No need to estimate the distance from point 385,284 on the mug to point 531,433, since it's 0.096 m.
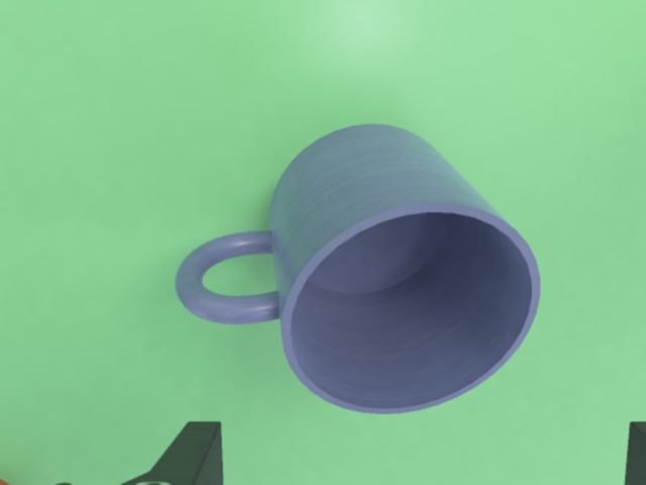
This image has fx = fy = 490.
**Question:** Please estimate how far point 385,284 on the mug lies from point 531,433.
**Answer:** 0.096 m.

